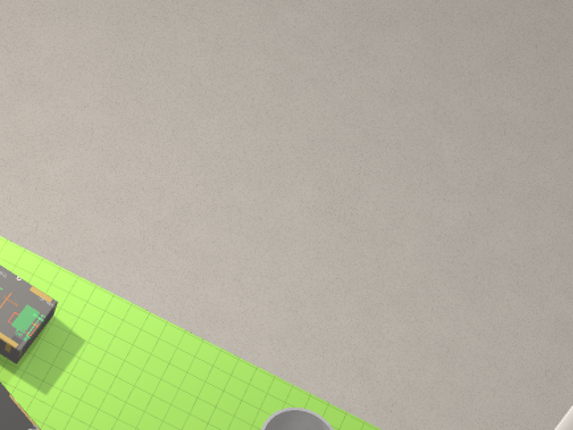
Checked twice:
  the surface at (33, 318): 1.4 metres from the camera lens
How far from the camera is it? The stated value is 1.4 metres.
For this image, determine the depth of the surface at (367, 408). 2.32 metres.
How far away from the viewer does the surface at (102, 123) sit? 2.46 metres from the camera.
